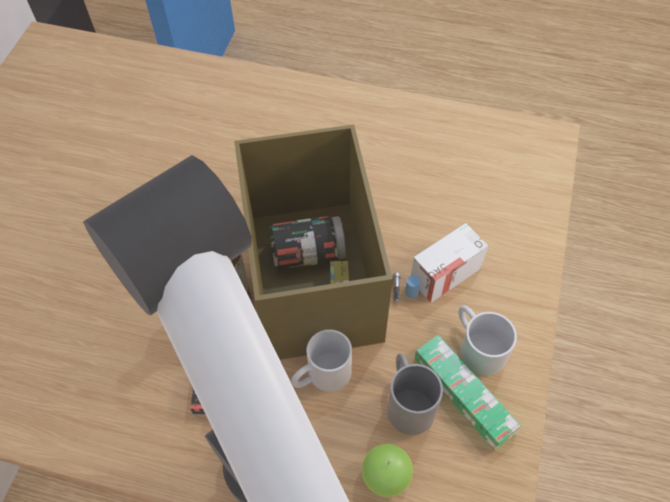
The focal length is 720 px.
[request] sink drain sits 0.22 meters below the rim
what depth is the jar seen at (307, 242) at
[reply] 1.237 meters
